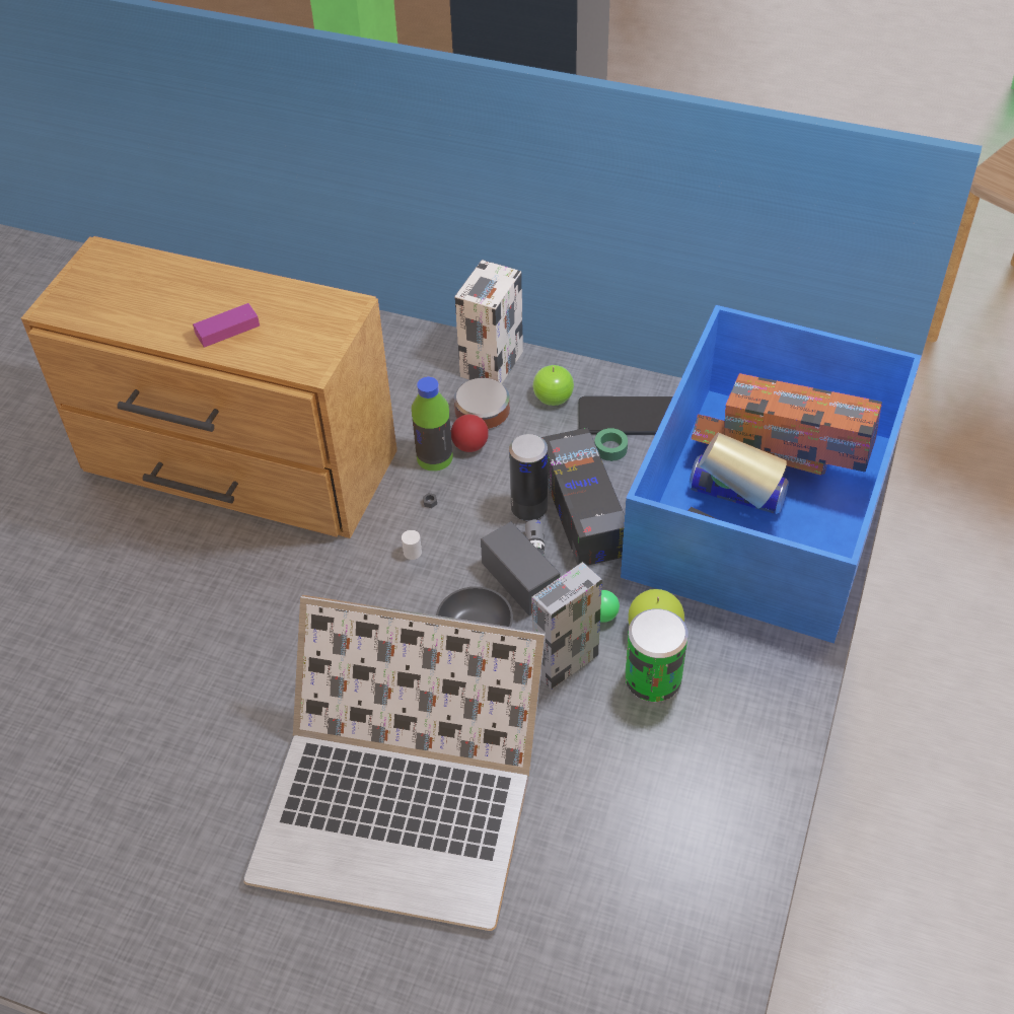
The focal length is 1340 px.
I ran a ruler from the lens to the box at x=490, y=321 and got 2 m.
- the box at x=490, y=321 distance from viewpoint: 2 m
